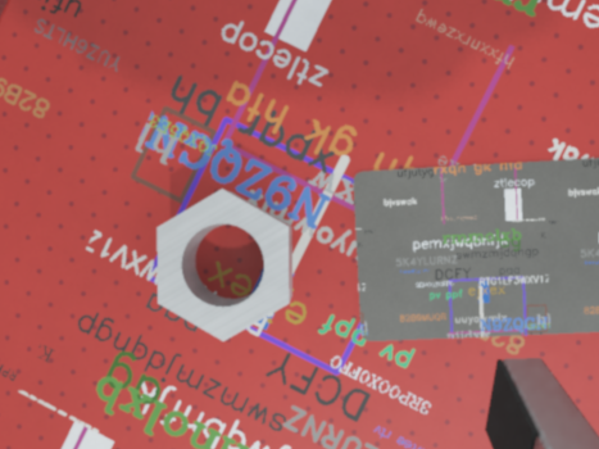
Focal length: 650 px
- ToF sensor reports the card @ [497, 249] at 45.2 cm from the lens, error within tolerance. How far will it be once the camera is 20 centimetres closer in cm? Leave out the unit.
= 25.2
